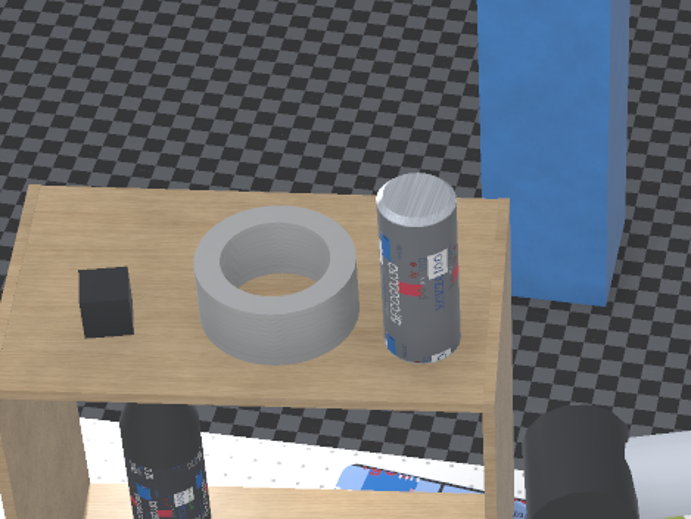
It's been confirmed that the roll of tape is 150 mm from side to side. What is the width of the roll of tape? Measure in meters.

0.15

